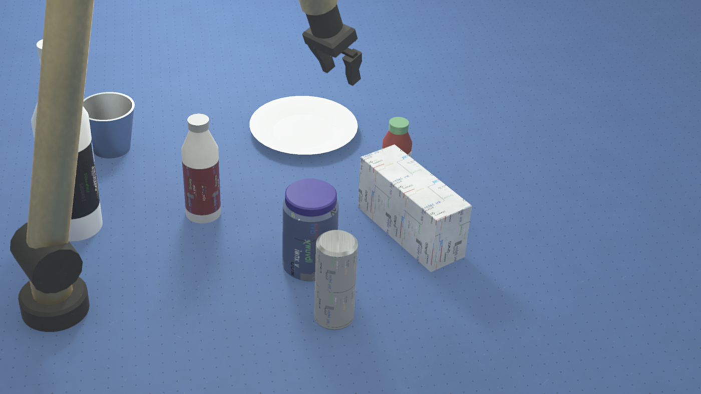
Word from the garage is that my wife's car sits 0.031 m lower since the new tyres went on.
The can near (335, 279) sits 1.29 m from the camera.
